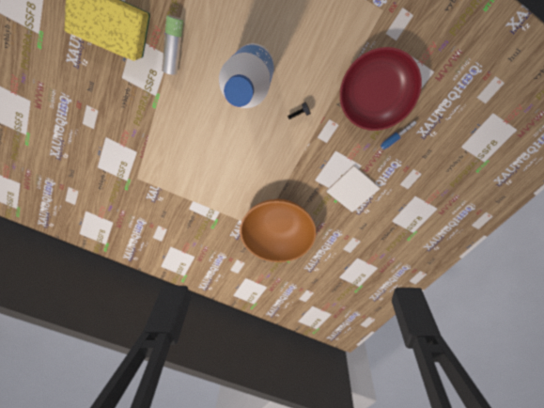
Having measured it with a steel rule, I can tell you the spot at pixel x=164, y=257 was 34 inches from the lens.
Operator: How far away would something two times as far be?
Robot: 68 inches.
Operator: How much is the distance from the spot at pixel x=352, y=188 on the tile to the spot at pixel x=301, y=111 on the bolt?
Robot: 8.2 inches.
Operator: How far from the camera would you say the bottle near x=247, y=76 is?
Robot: 17.5 inches.
